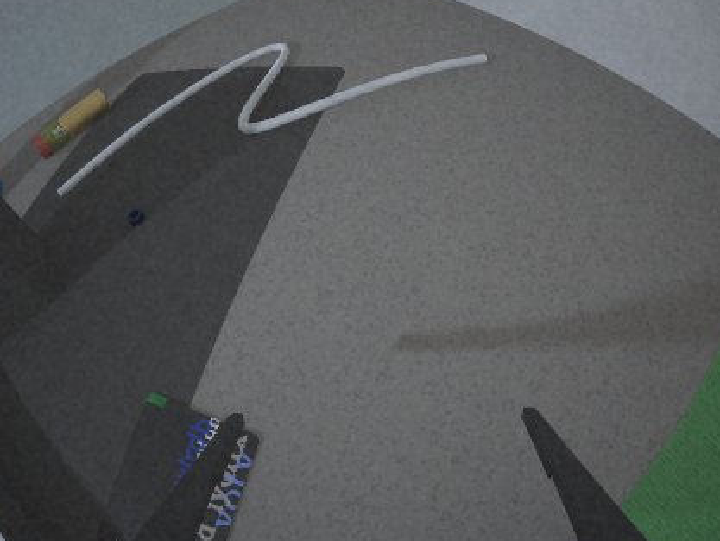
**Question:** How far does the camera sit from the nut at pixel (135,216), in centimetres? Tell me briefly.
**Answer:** Around 21 cm.

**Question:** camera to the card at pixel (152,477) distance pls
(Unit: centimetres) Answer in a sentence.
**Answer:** It's roughly 14 cm from the lens.

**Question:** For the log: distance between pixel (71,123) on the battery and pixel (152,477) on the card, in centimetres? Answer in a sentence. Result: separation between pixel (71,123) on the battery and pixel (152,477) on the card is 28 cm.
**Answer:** You said it's 28 cm.

